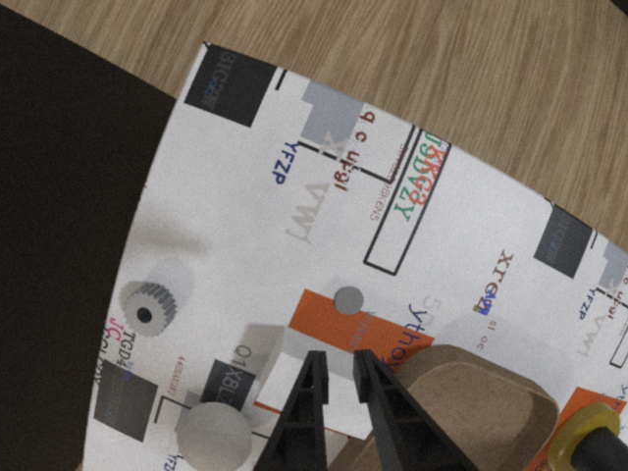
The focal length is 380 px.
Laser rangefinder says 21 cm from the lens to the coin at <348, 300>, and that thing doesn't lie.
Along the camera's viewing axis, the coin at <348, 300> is 21 cm out.
